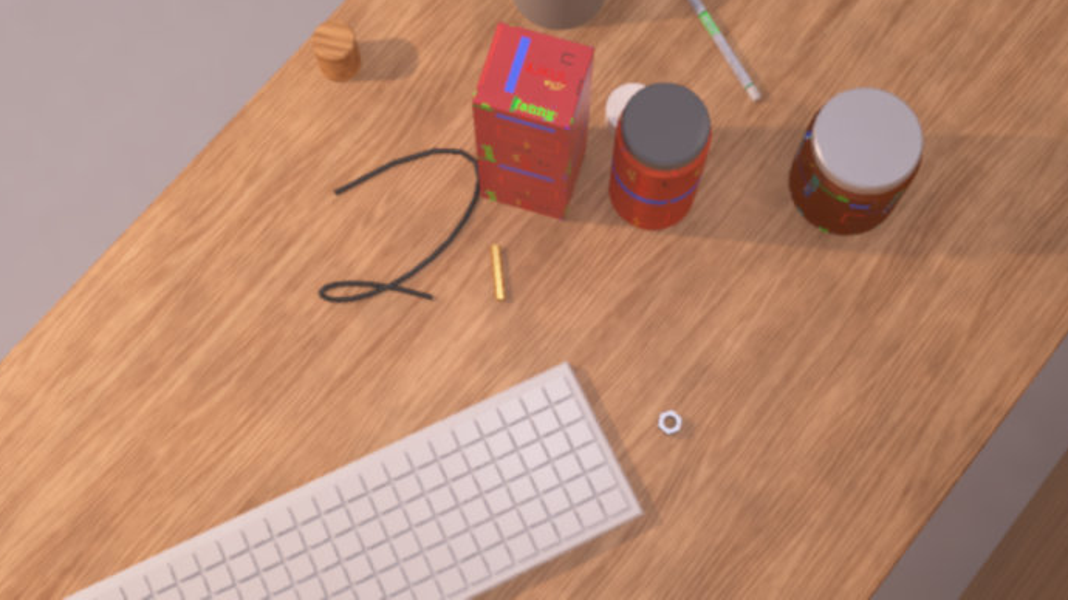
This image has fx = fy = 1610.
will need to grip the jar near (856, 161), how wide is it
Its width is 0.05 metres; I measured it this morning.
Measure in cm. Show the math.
Actual span ≈ 5.0 cm (from the question)
So the width is 5.0 cm.
